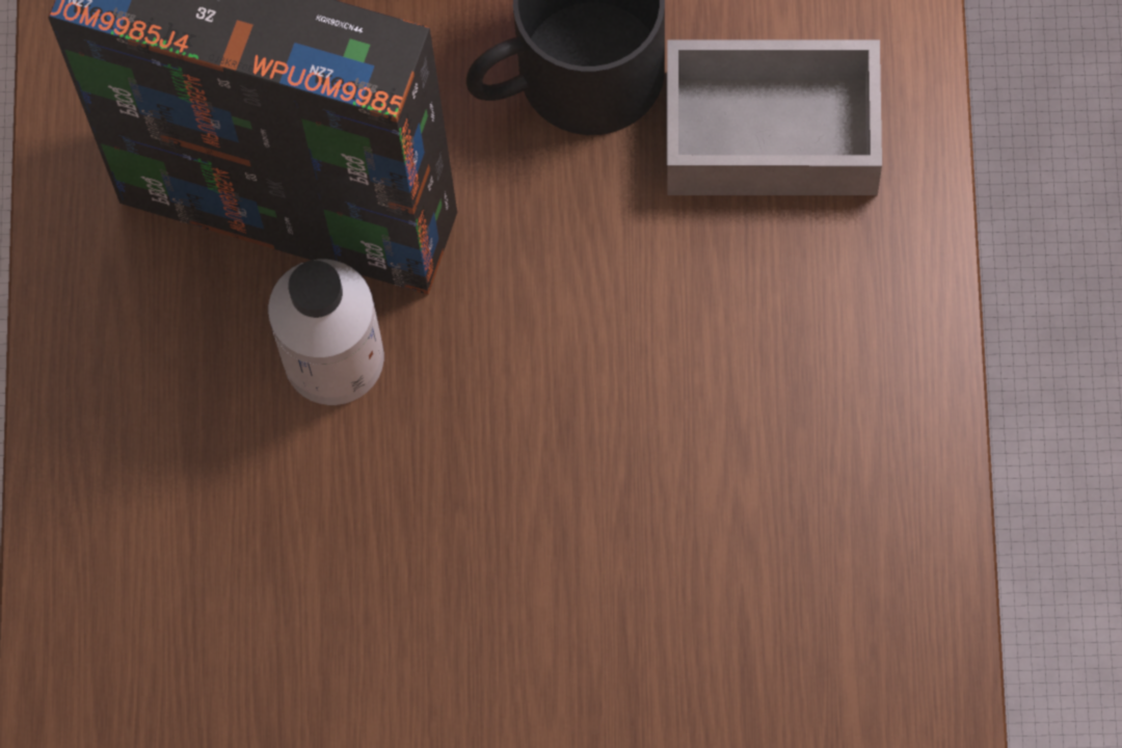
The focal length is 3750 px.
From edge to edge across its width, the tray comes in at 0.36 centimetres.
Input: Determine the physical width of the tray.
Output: I think there's been a mix-up: it looks like 13 centimetres, not 0.36 centimetres.
